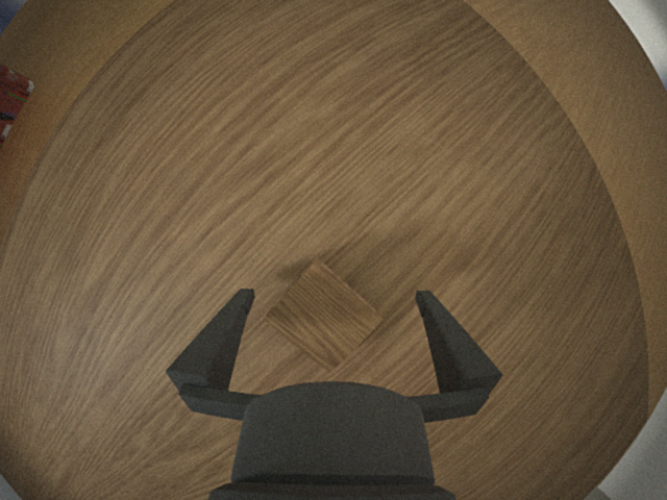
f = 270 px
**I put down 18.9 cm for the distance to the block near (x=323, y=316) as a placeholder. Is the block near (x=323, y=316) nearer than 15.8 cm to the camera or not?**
Yes.

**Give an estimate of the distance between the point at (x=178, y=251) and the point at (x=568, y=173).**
30.1 cm.

